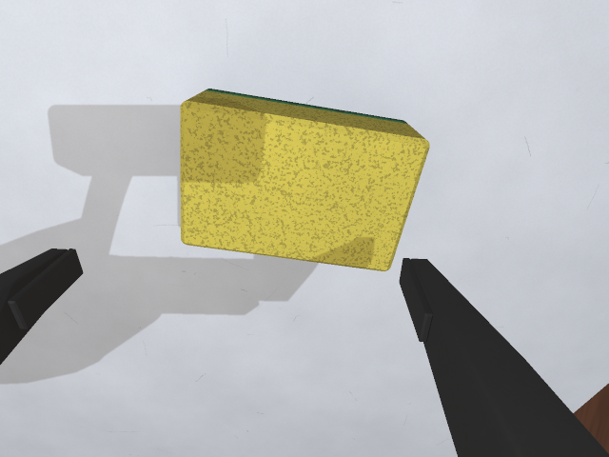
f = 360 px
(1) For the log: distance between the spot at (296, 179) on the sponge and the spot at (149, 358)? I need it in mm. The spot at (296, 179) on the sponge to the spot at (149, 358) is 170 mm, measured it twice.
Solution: 170
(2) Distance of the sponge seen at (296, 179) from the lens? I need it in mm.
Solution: 136
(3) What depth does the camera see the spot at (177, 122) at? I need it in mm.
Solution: 162
